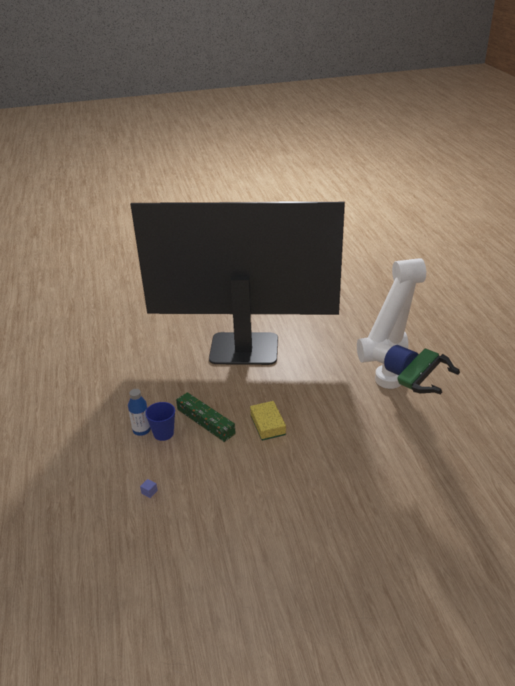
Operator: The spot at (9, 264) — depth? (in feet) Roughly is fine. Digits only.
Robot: 9
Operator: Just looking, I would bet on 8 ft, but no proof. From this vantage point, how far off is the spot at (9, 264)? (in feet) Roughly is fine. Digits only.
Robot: 9
